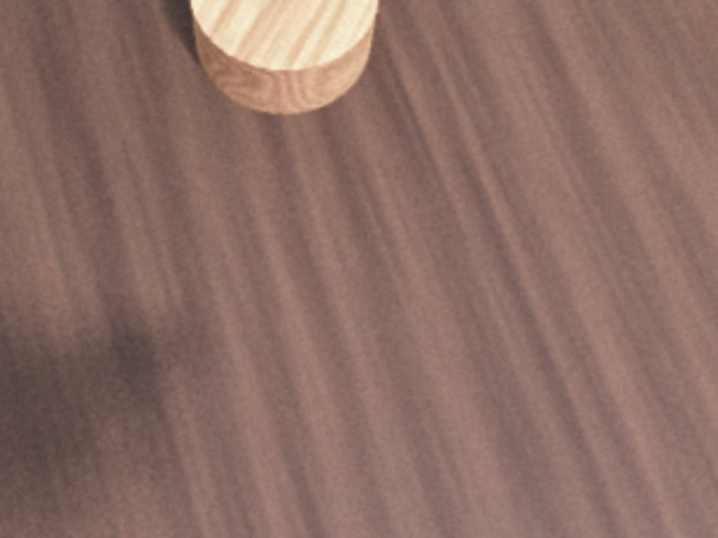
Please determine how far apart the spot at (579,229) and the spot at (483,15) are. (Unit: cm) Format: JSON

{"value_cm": 6.7}

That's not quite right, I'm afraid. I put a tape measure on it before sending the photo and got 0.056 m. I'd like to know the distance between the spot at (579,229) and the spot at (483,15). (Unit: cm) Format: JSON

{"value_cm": 5.6}

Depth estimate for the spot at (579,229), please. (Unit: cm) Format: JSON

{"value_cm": 22.5}

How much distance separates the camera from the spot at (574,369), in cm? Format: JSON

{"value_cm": 21.6}

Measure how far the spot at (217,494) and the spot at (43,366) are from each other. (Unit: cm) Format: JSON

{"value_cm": 4.3}

